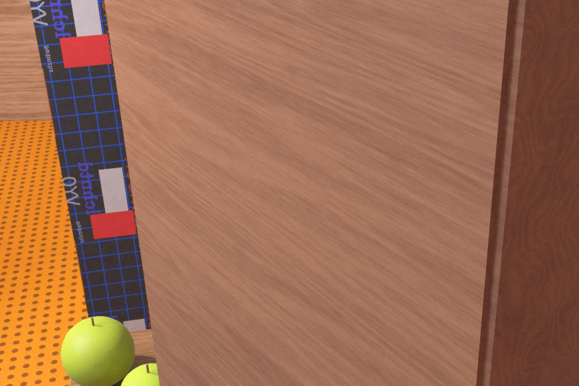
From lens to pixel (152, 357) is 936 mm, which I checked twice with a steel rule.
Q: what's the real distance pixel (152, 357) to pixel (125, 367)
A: 62 mm.
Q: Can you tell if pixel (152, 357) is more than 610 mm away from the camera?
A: Yes.
